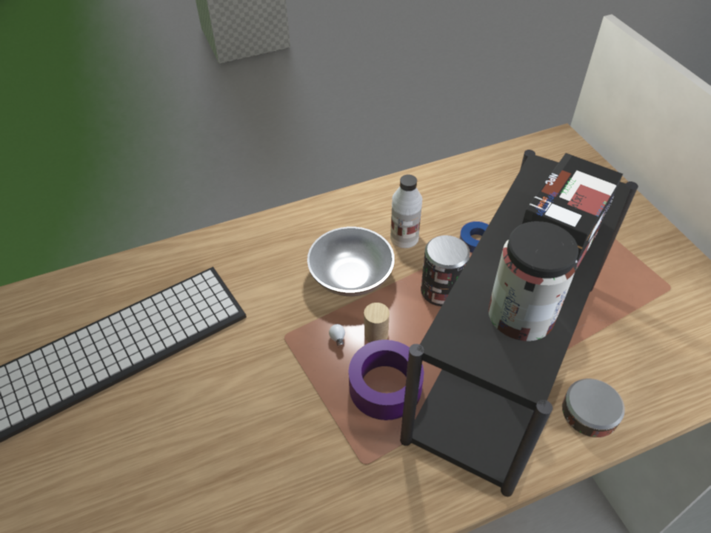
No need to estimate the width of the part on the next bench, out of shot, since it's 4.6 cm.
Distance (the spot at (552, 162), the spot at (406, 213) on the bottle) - 26.9 cm
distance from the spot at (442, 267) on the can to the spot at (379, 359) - 17.9 cm
